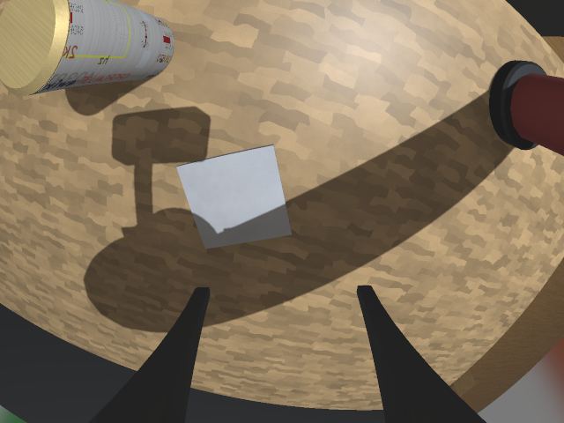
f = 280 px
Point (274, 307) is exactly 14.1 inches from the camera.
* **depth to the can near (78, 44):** 3.7 inches.
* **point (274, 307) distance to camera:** 14.1 inches.
